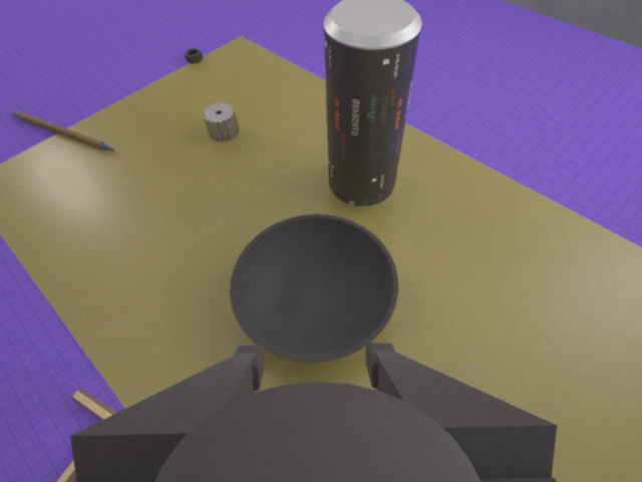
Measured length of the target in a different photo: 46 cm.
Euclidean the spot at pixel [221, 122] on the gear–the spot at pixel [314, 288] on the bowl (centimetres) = 17.3
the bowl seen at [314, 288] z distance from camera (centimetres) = 26.9
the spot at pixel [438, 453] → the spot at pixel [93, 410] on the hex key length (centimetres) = 22.8
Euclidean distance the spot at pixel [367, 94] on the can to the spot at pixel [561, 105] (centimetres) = 25
